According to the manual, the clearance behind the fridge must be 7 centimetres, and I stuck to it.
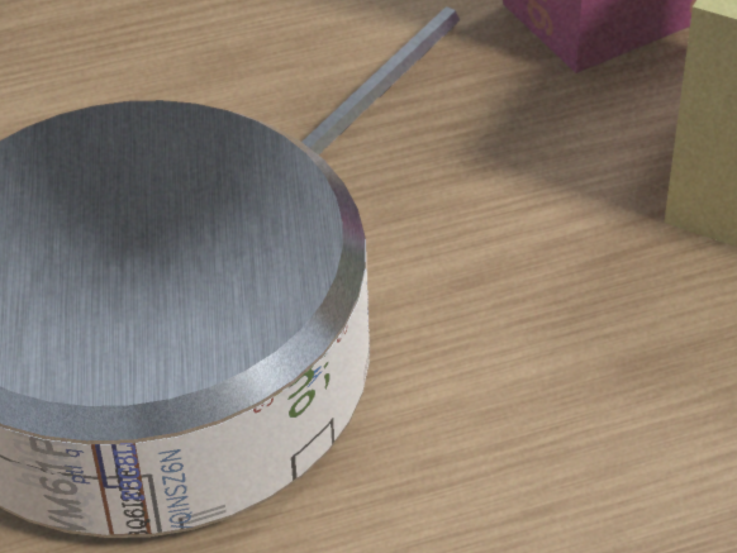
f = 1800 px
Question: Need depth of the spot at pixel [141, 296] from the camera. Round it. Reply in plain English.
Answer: Seen from the camera, the spot at pixel [141, 296] lies at a depth of 31 centimetres.

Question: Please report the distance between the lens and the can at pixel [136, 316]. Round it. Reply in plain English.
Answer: The camera sees the can at pixel [136, 316] at a depth of 31 centimetres.

